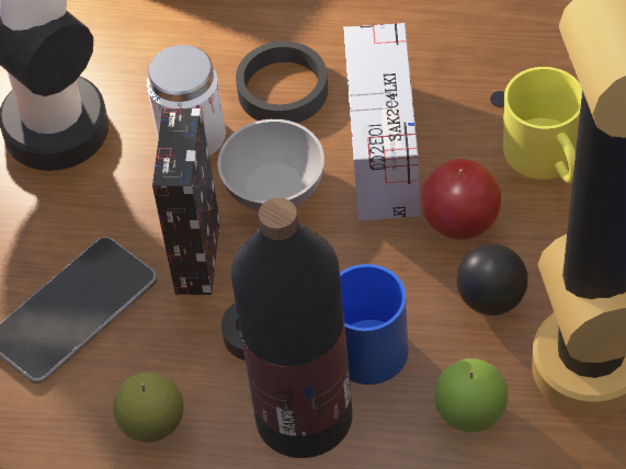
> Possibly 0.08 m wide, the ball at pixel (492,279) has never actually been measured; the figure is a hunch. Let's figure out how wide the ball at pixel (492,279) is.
roughly 0.06 m
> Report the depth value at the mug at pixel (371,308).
roughly 1.86 m
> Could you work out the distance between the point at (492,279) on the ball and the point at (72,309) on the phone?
roughly 0.4 m
